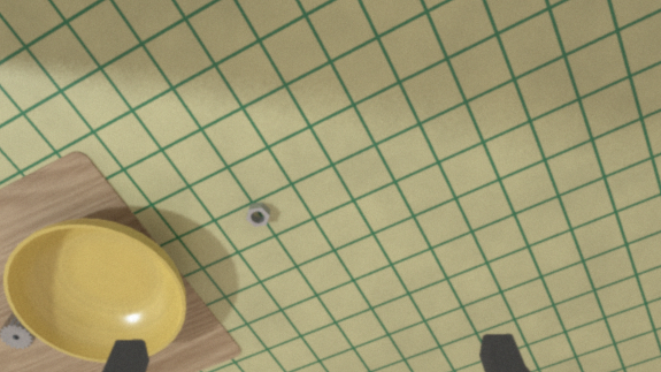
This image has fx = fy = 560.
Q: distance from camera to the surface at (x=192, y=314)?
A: 48.4 centimetres
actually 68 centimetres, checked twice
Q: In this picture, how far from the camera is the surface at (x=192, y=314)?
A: 68 centimetres
